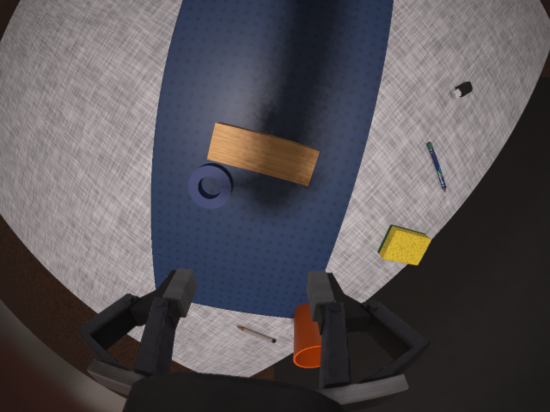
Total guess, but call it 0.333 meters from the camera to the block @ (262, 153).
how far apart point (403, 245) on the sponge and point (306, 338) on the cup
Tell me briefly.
It comes to 0.216 meters.
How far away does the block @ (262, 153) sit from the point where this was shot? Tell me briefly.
It's about 0.277 meters away.
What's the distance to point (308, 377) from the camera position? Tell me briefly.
0.576 meters from the camera.
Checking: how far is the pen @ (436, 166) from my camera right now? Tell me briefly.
0.314 meters.
